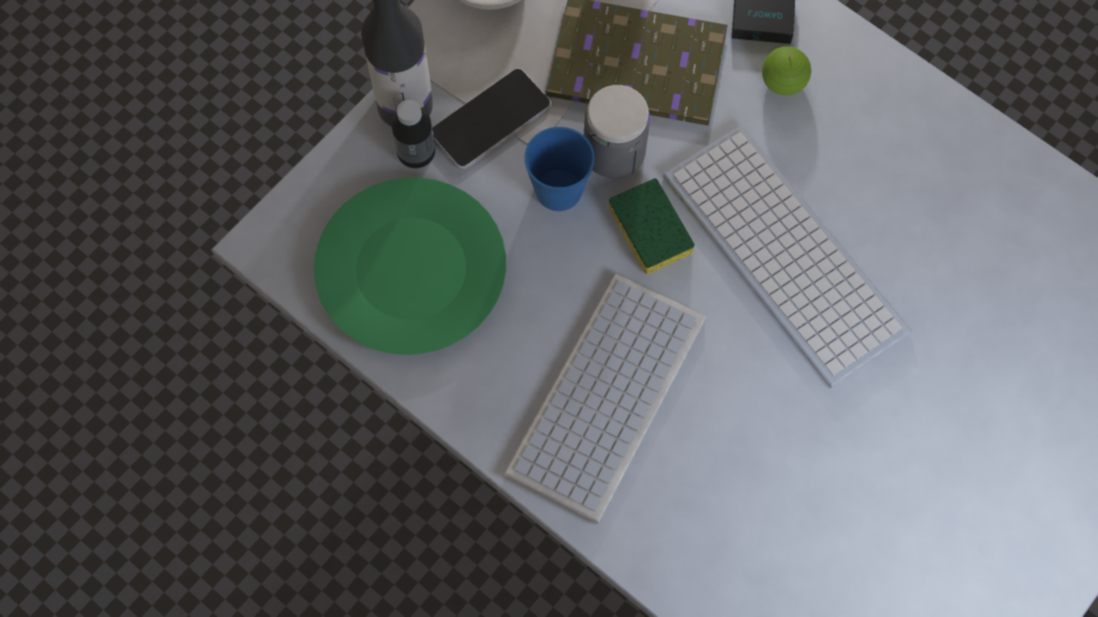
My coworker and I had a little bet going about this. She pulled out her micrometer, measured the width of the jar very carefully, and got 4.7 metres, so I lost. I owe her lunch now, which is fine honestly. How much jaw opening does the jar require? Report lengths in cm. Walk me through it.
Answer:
4.7 metres can't be right, so I'll go by the picture.
Depth ~ 188.3 cm
Endpoints: (584, 129), (648, 133)
Apparent size = sqrt((648 - 584)**2 + (133 - 129)**2) = 64 px
Focal length ~ 1480 px
True size = depth * apparent size / focal length = 188.3 * 64 / 1480 = 8.1 cm
